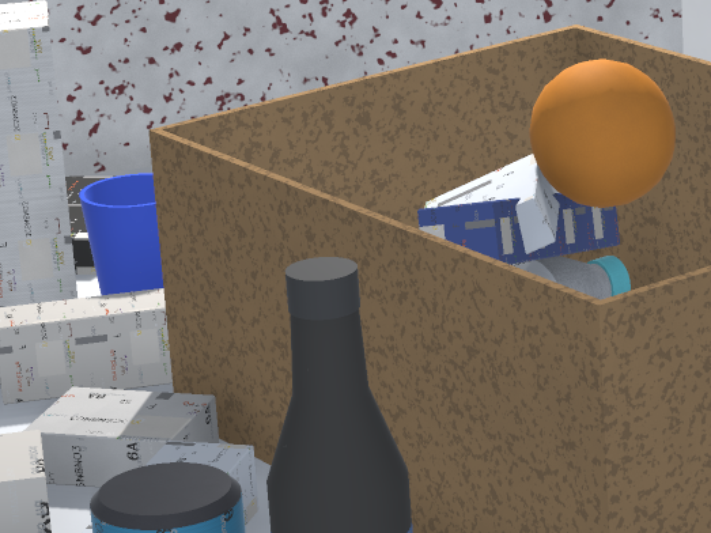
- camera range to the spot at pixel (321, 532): 128 cm.
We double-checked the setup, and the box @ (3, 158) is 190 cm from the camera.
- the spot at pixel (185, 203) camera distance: 171 cm.
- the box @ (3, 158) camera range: 190 cm.
